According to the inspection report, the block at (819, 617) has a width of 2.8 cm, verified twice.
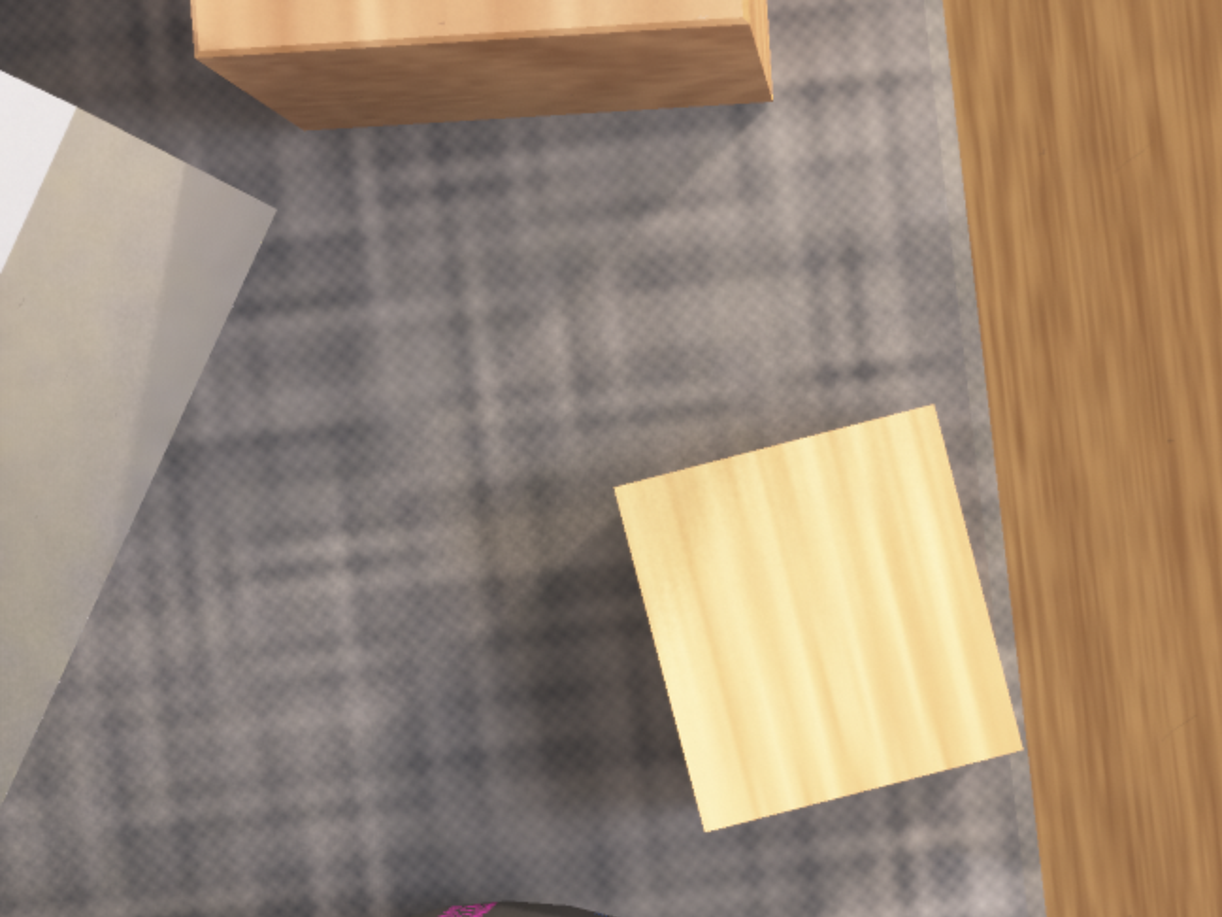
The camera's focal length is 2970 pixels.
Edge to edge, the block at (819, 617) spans 2.8 cm.
